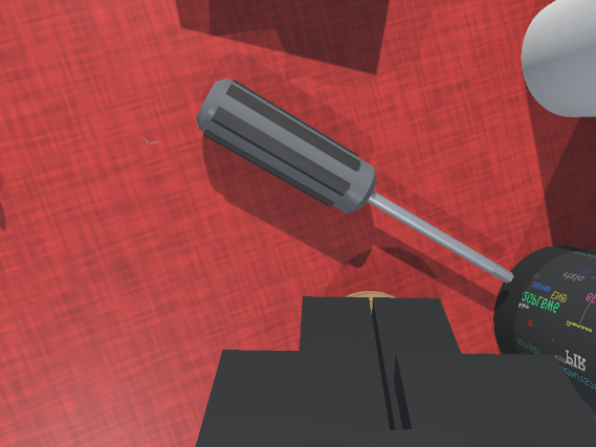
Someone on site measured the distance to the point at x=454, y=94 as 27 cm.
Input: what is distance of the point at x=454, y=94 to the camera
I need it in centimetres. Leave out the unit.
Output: 27
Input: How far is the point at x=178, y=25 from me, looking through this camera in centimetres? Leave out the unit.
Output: 24
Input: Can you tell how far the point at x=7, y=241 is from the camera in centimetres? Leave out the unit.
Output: 23
